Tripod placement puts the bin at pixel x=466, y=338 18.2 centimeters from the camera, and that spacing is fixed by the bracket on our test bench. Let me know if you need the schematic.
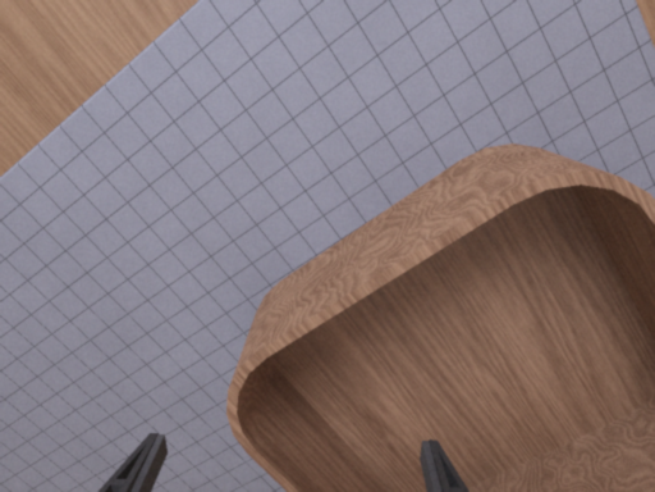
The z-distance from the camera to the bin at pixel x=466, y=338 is 18.2 centimeters.
